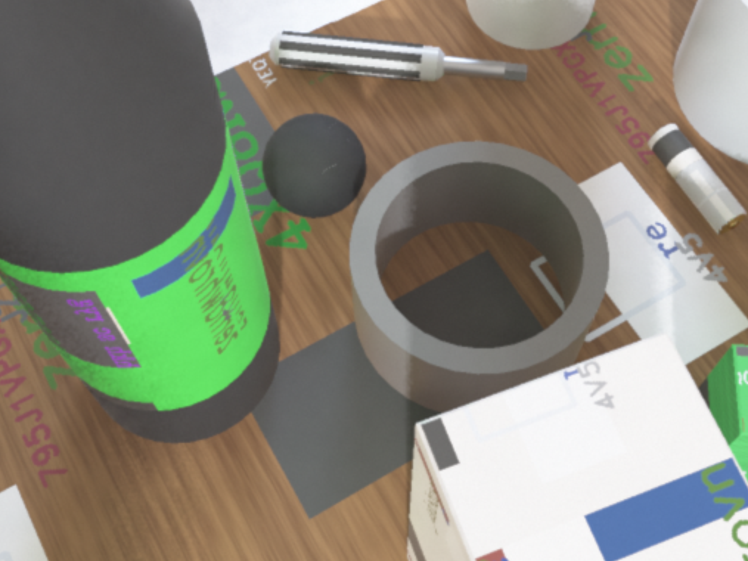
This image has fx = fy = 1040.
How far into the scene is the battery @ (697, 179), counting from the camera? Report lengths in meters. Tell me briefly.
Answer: The depth is 0.432 m.
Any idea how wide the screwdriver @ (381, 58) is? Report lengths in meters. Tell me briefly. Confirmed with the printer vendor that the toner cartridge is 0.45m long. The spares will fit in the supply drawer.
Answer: About 0.016 m across.
